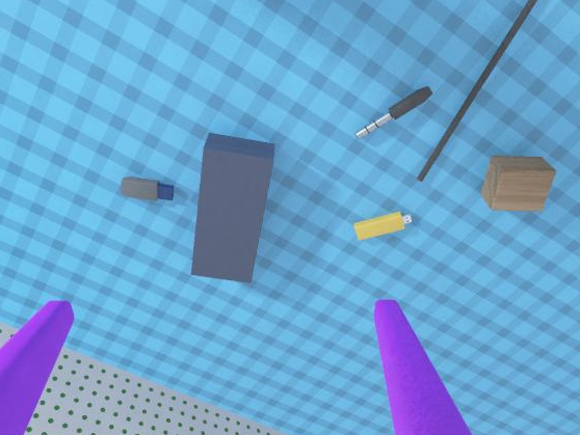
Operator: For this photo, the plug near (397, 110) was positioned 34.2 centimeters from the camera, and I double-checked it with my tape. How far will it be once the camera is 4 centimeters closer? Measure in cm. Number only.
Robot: 30.2
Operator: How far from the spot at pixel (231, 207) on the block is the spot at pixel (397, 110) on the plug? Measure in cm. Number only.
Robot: 14.2
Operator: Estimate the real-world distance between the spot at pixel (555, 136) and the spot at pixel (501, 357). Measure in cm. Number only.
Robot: 24.5
